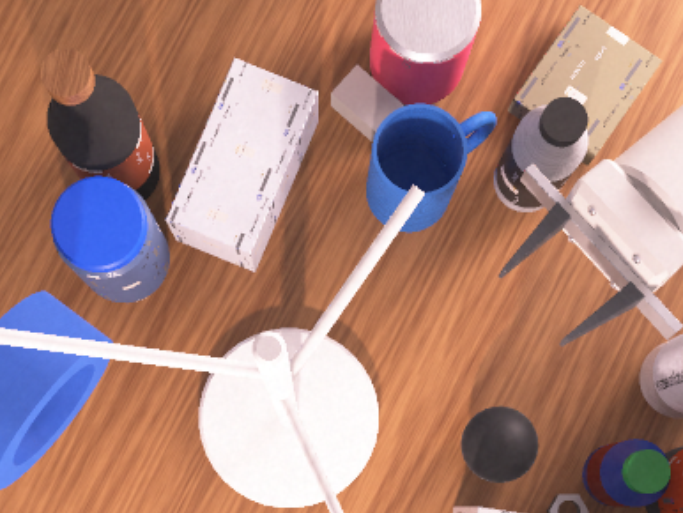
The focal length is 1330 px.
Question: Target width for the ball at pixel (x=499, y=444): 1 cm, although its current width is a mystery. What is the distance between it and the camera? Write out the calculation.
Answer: True size ≈ 5.5 cm
Edges: (473, 418), (527, 472)
Apparent size = √((527 - 473)² + (472 - 418)²) = 76 px
Depth = focal length × true size / apparent size = 1330 × 5.5 / 76 = 96.2 cm
